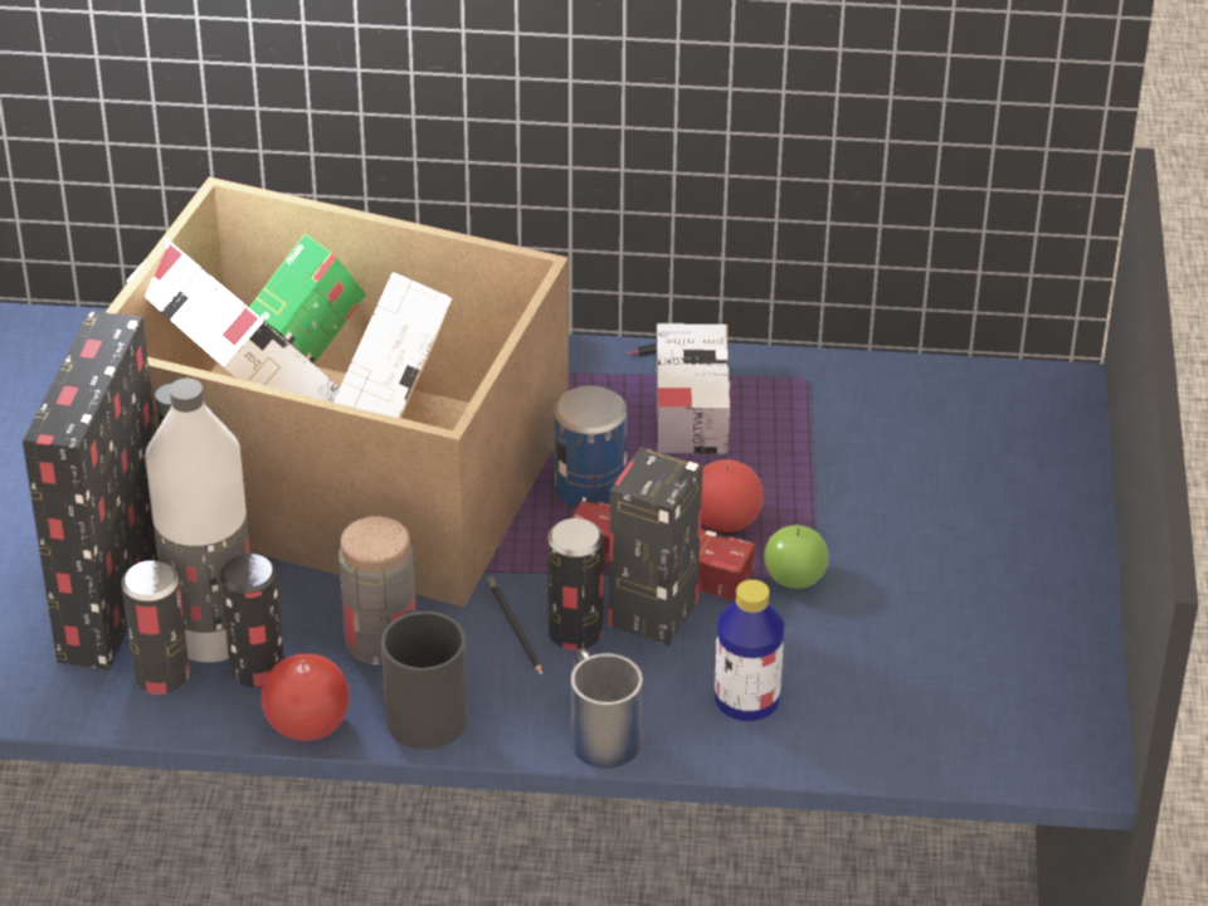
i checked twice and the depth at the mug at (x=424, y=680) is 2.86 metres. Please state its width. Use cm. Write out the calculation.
Distance from the camera ≈ 286.0 cm, as given
Edges: (384, 680), (465, 677)
Size in the image = sqrt((465 - 384)^2 + (680 - 677)^2) = 81 px
Focal length ≈ 3060 px
Physical size = distance from the camera * size in the image / focal length = 286.0 * 81 / 3060 = 7.6 cm
